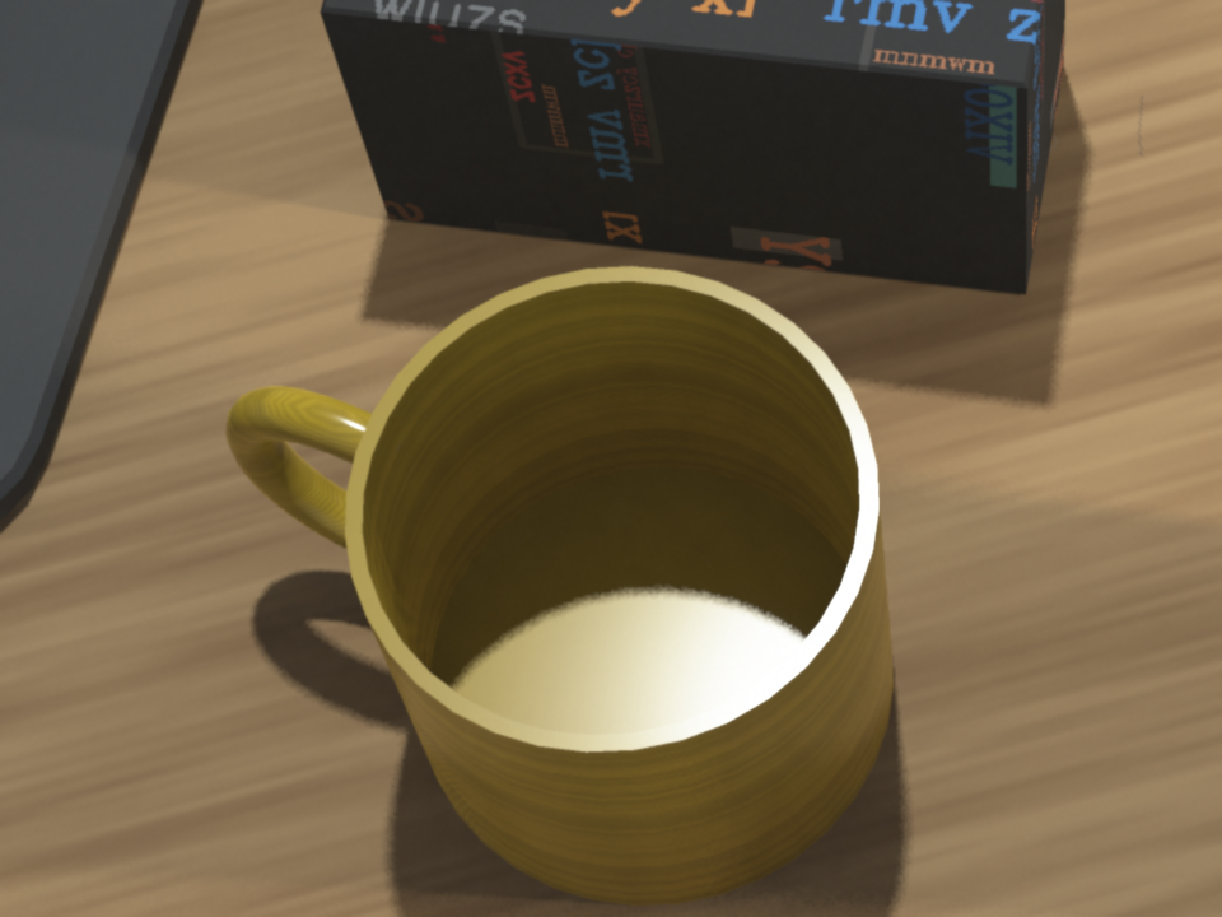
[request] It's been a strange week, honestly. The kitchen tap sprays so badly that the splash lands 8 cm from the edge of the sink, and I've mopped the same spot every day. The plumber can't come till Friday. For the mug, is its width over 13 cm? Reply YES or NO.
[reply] NO
